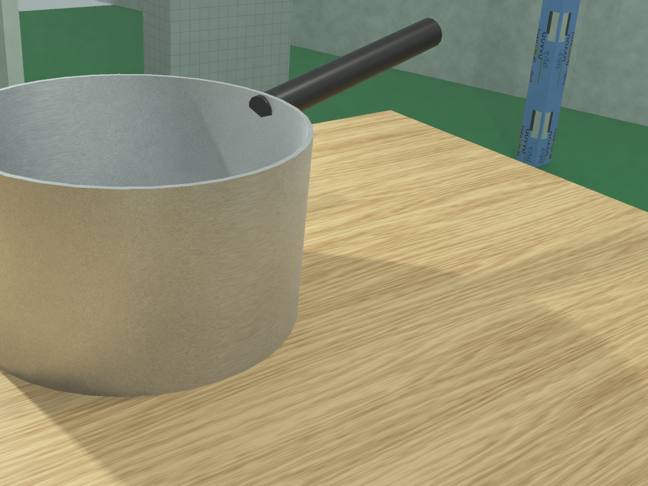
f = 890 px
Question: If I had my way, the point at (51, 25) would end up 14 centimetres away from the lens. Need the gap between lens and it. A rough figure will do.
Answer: 444 centimetres

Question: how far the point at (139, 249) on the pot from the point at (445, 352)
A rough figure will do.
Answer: 19 centimetres

